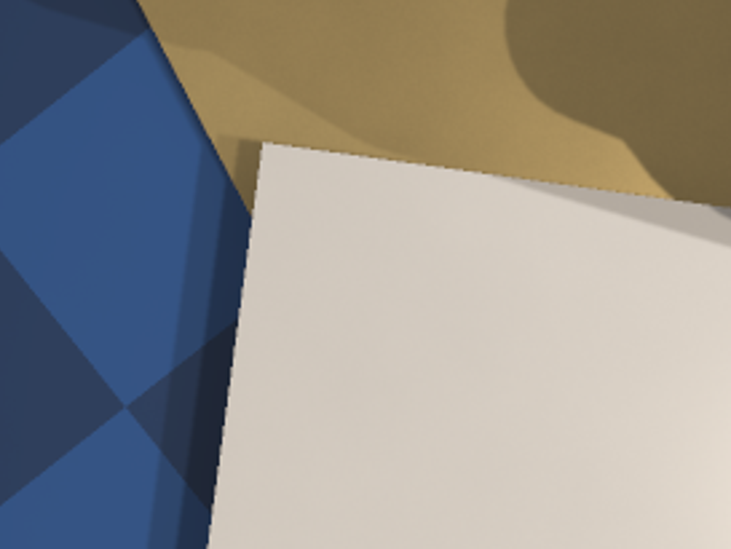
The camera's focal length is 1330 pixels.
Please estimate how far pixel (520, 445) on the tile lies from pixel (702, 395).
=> About 33 mm.
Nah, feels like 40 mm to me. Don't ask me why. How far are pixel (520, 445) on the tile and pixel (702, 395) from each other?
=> About 33 mm.
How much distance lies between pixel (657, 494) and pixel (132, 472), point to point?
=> About 93 mm.
